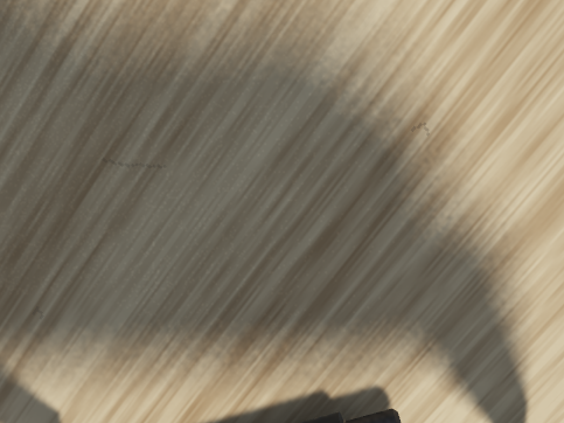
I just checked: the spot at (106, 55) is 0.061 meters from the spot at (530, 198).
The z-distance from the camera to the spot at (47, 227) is 0.082 meters.
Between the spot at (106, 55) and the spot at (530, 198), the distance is 0.061 meters.
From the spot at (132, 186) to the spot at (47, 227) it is 0.014 meters.
